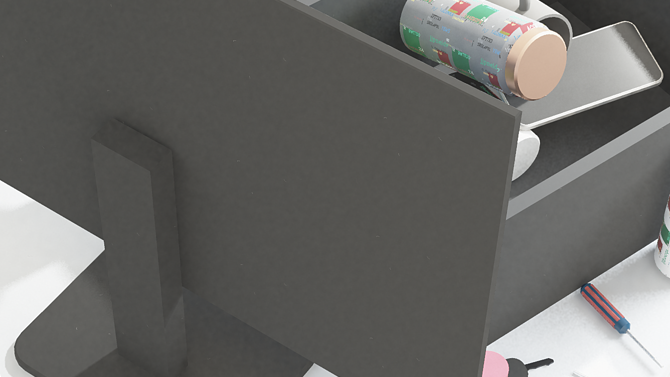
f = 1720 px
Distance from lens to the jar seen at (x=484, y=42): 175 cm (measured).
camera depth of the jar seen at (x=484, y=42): 175 cm.
